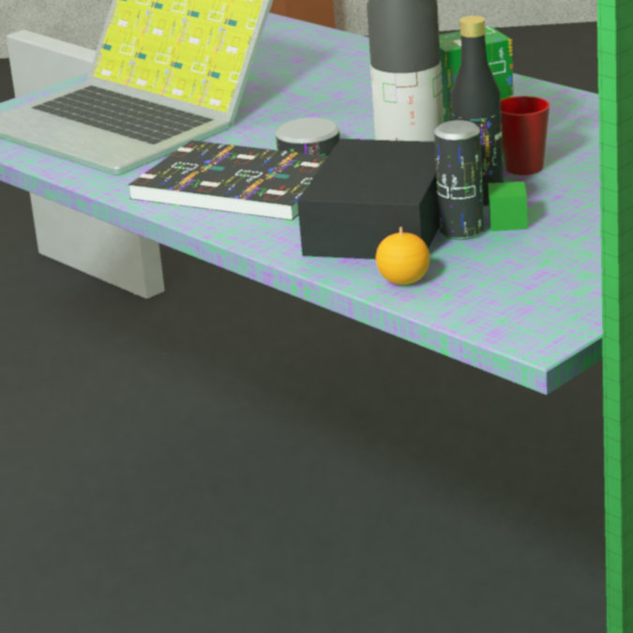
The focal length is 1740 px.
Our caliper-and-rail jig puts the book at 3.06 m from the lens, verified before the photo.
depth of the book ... 3.06 m
